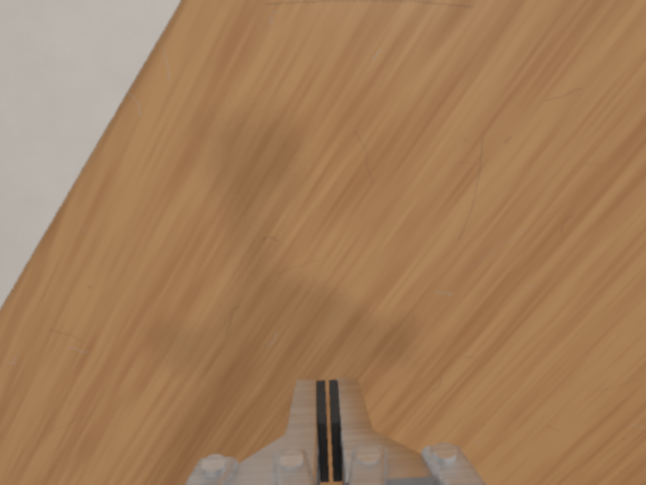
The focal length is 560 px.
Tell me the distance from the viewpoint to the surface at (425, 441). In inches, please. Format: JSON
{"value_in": 12.1}
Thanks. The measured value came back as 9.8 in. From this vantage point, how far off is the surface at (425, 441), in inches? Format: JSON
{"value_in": 9.8}
